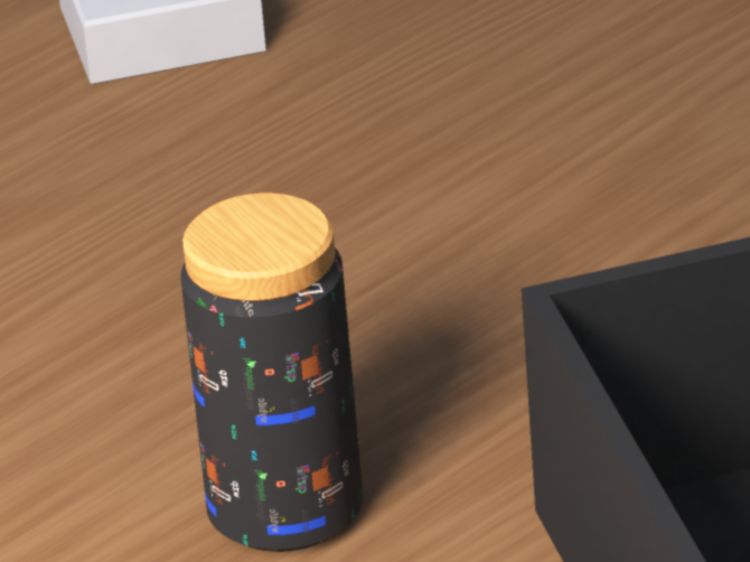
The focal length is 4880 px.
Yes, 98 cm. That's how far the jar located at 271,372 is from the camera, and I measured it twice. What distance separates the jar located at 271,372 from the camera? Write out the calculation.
Depth = 98.0 cm, as given
Answer: 98.0 cm
